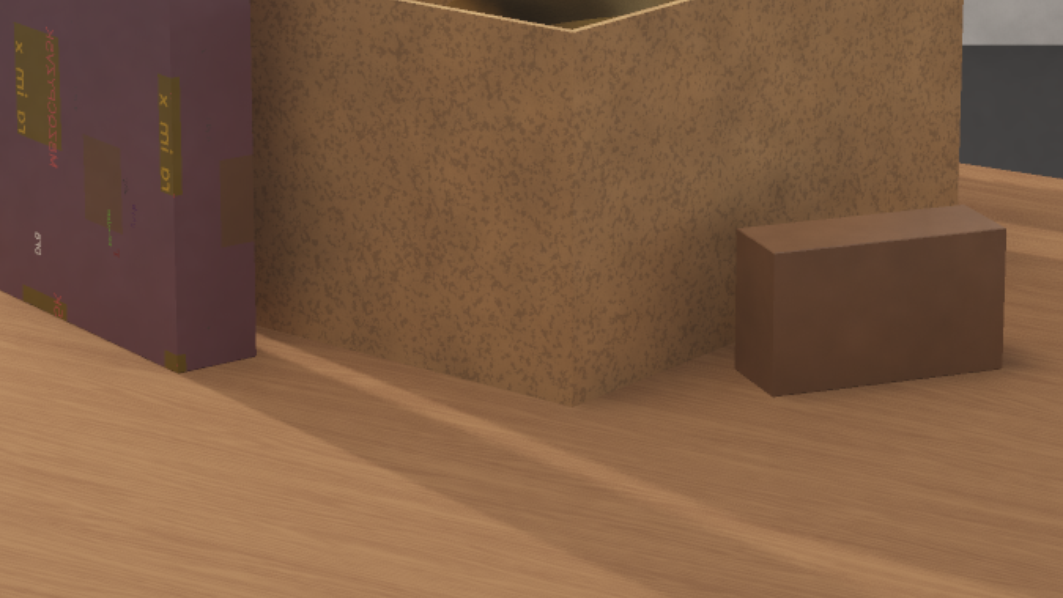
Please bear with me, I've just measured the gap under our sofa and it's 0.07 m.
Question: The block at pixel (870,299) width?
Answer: Something like 0.1 m.

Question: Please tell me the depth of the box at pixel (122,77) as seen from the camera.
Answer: Close to 2.22 m.

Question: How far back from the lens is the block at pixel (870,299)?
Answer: Close to 2.2 m.

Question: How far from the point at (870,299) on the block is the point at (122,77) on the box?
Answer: Around 0.46 m, point to point.

